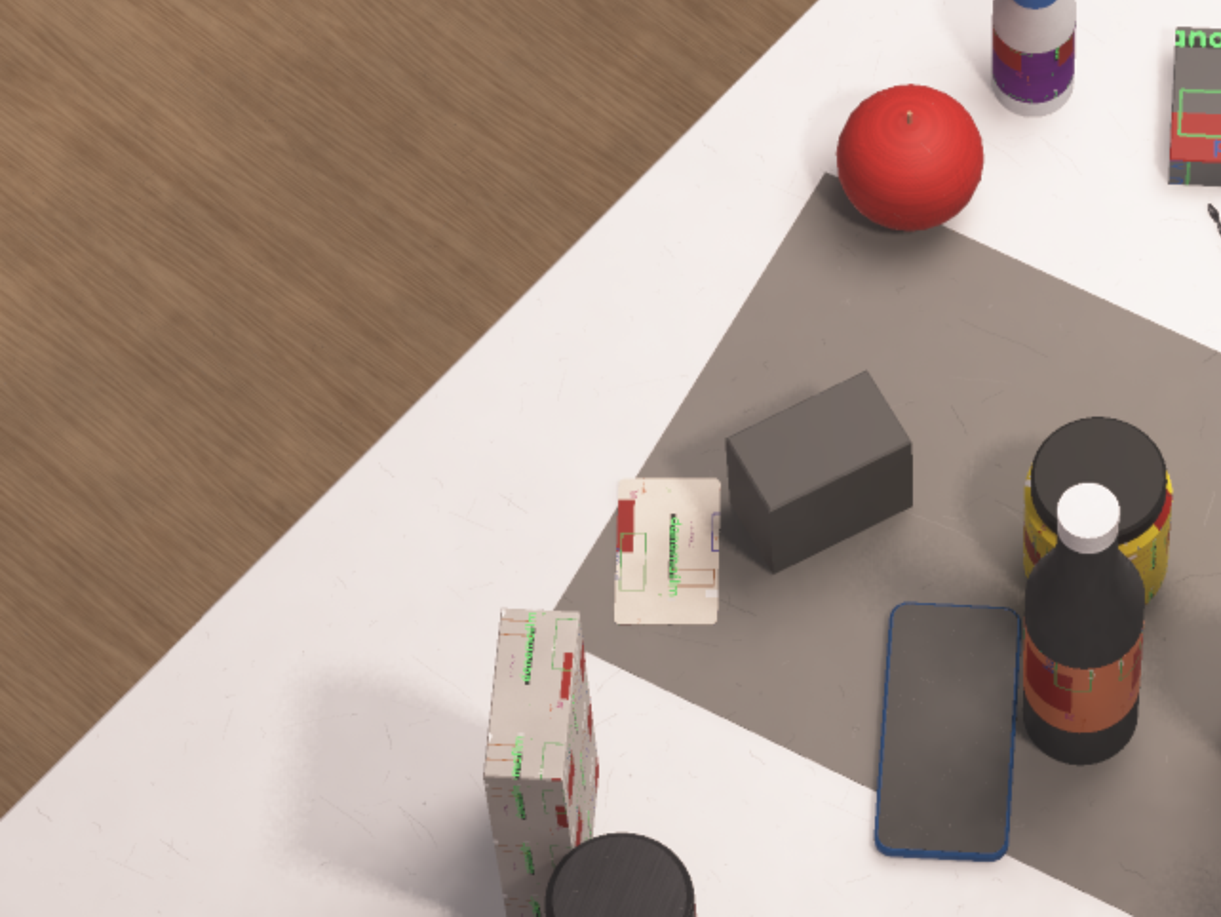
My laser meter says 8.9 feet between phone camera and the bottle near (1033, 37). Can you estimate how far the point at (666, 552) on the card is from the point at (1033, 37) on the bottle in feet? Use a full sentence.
The 3D distance between the point at (1033, 37) on the bottle and the point at (666, 552) on the card comes to 0.9 feet.
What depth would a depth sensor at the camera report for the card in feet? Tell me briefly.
Measured from the camera, the card is 8.7 feet away.
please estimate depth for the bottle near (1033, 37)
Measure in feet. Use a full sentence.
The distance from the camera to the bottle near (1033, 37) is 8.9 feet.
